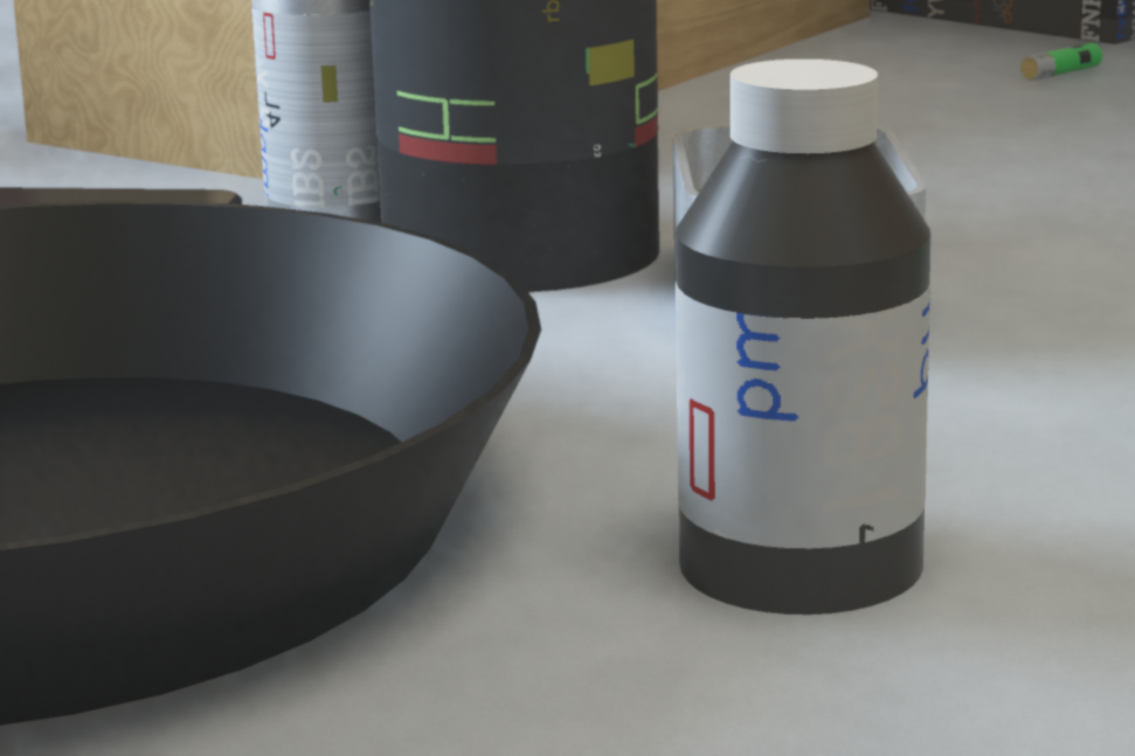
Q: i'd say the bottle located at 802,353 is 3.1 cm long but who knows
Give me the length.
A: 11.4 cm
